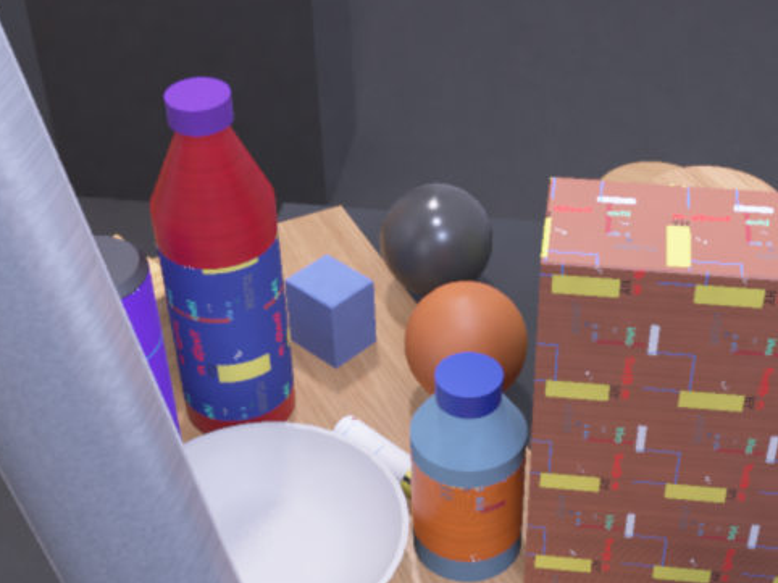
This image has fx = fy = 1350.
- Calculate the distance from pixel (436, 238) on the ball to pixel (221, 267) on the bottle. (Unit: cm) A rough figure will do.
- about 16 centimeters
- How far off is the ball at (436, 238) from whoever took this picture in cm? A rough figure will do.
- about 77 centimeters
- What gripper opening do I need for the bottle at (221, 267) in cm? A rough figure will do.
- about 6 centimeters
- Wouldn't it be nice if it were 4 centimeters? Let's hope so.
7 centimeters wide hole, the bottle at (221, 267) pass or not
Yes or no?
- yes
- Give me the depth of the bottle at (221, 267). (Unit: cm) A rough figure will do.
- about 65 centimeters
